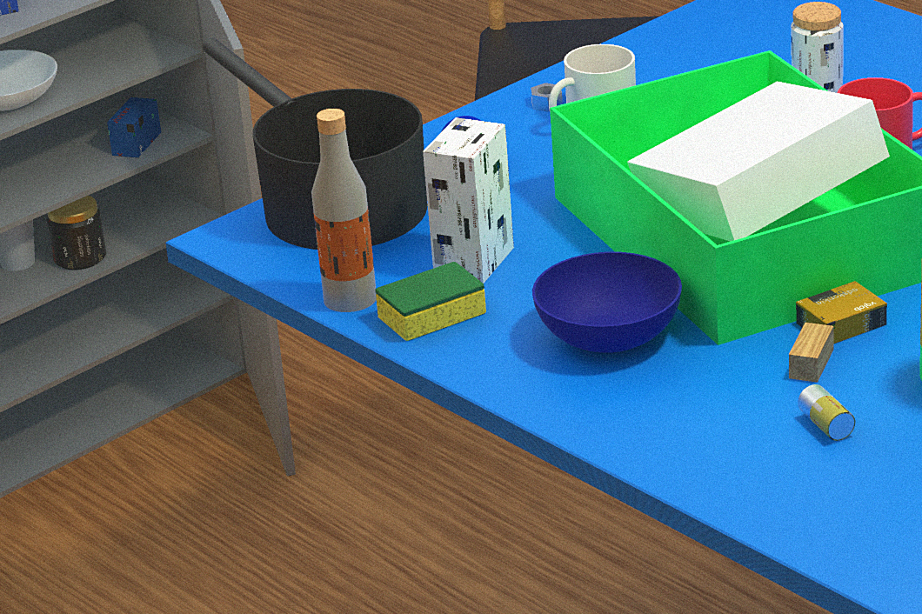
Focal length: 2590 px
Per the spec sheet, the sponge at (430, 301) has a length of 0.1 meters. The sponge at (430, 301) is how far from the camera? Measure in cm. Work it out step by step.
Physical span ≈ 10.0 cm (from the question)
Edge pixels: (380, 318), (482, 283)
Span in the image = sqrt((482 - 380)^2 + (318 - 283)^2) = 108 px
Depth = focal length * physical span / span in the image = 2590 * 10.0 / 108 = 239.8 cm
